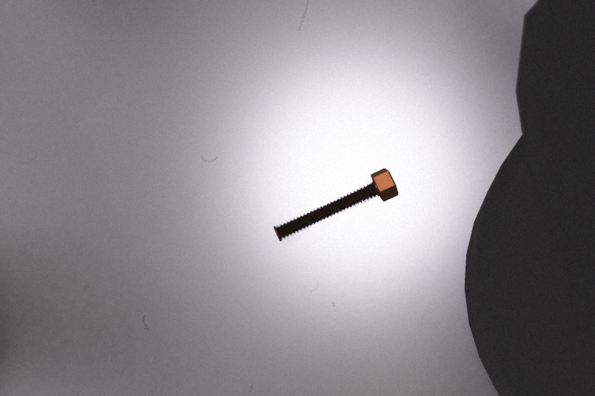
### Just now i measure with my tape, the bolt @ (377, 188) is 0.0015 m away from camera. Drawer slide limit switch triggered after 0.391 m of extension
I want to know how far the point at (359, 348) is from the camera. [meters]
about 0.209 m

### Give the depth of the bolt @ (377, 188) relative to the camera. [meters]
That 0.0015 m doesn't fit this picture. I'd estimate 0.213 m.

